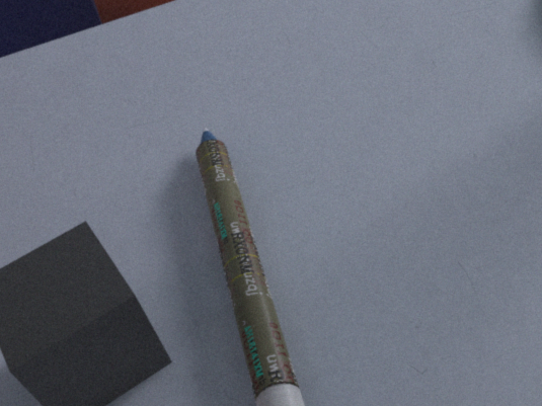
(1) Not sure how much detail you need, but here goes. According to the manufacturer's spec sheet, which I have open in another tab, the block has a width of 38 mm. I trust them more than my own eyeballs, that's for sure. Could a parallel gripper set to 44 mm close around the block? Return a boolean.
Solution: true
